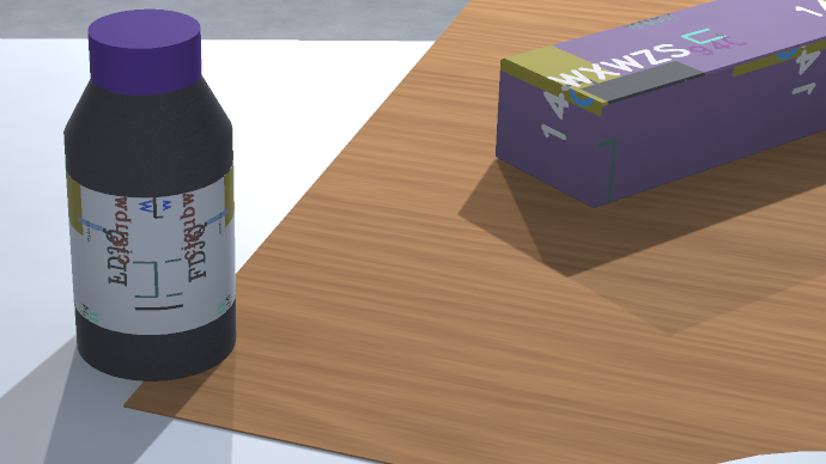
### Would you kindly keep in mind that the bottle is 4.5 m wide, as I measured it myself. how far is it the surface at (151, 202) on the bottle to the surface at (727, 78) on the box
Around 23.3cm

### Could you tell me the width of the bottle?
I think there's been a mix-up: it looks like 4.5cm, not 4.5 m.

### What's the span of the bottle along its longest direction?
Around 10.2cm

